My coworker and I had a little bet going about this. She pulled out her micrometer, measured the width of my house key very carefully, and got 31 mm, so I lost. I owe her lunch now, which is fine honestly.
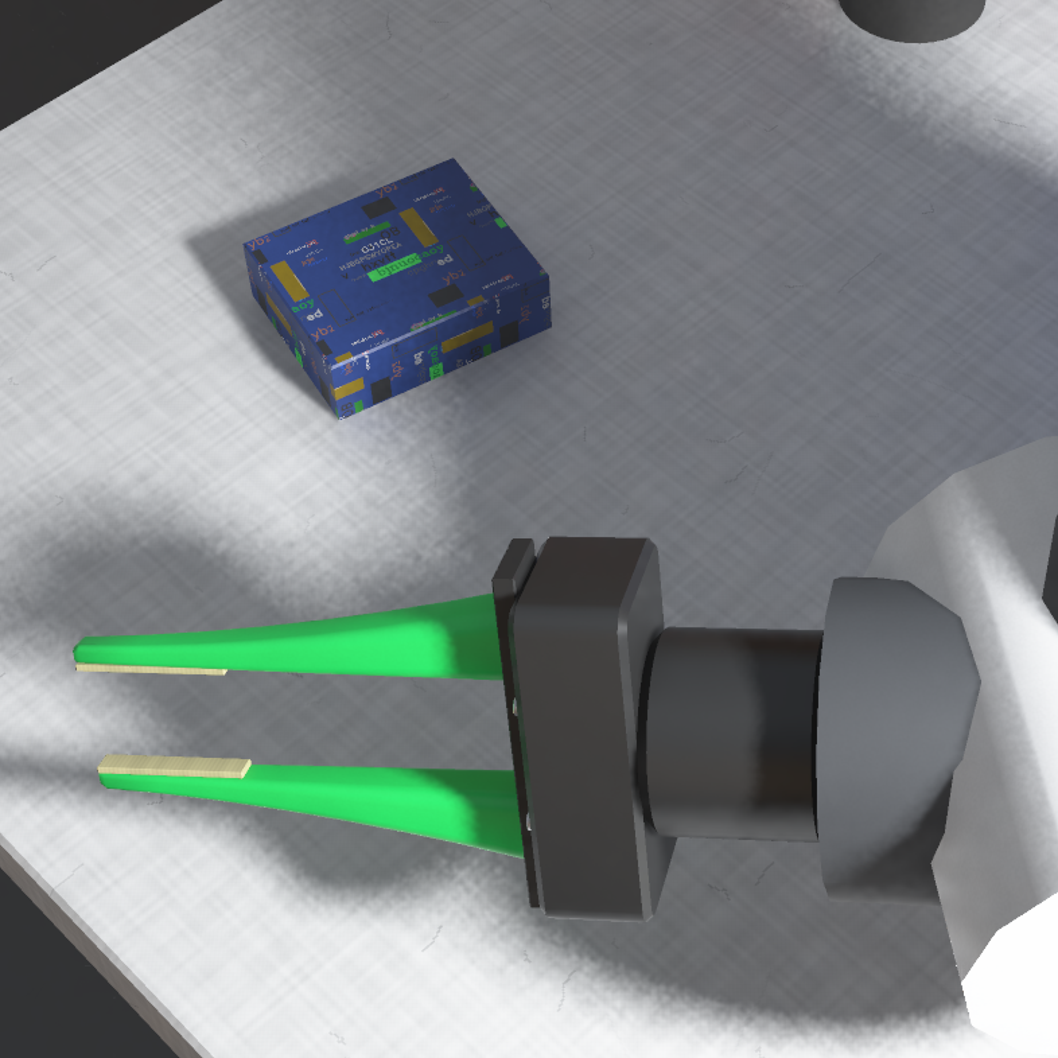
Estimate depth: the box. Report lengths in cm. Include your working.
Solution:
Actual size: about 9.0 cm
Opposite edges: (281, 336), (515, 233)
Apparent size = sqrt((515 - 281)^2 + (336 - 233)^2) = 256 px
Focal length: about 2310 px
Distance from the camera = focal length * actual size / apparent size = 2310 * 9.0 / 256 = 81.2 cm
